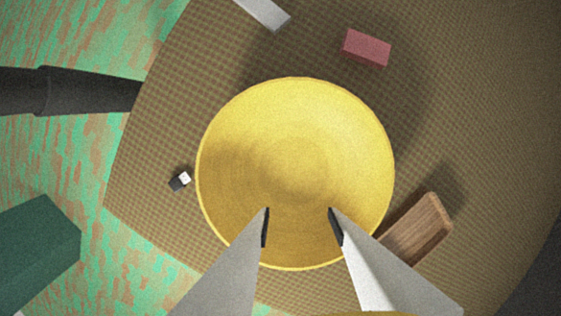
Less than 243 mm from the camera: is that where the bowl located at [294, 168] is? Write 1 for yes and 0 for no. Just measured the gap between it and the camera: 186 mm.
1
